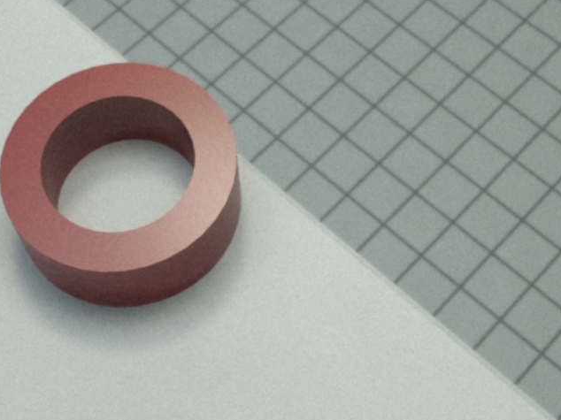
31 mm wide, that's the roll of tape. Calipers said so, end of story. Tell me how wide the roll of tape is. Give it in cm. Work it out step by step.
Physical span = 3.1 cm (your figure)
So the width is 3.1 cm.
